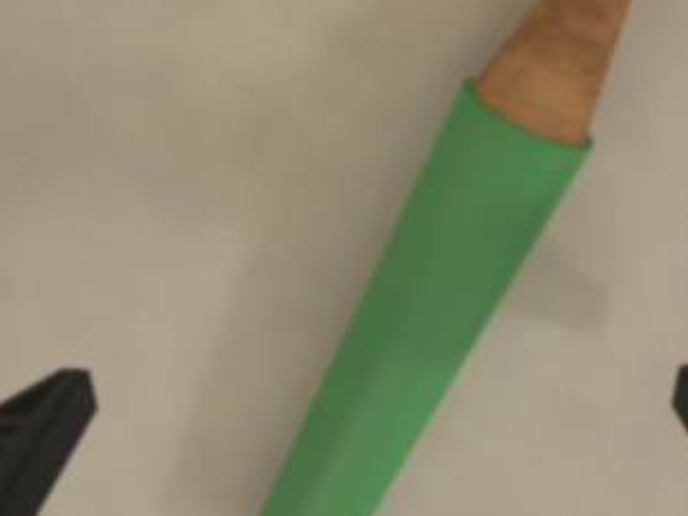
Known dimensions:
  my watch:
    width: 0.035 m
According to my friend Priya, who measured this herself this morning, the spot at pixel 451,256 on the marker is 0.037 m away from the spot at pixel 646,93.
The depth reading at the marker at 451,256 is 0.088 m.
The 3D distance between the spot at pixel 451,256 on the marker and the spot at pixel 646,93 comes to 0.037 m.
